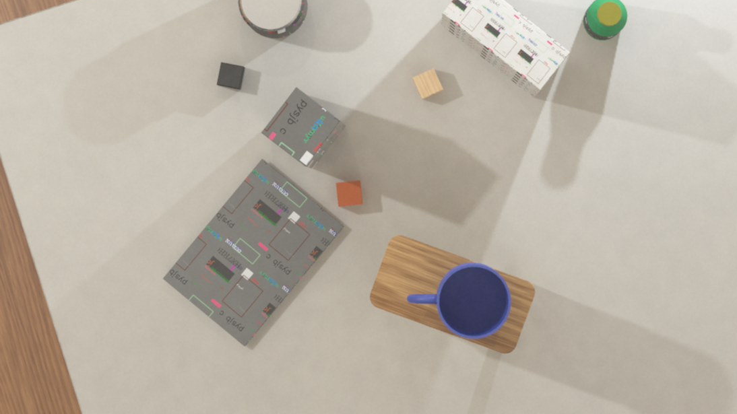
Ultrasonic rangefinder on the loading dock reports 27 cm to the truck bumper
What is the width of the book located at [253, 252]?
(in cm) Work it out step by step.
Distance from the camera ≈ 353.7 cm
Edge pixels: (212, 218), (294, 286)
Size in the image = √((294 - 212)² + (286 - 218)²) = 107 px
Focal length ≈ 2710 px
True size = distance from the camera · size in the image / focal length = 353.7 · 107 / 2710 = 14.0 cm
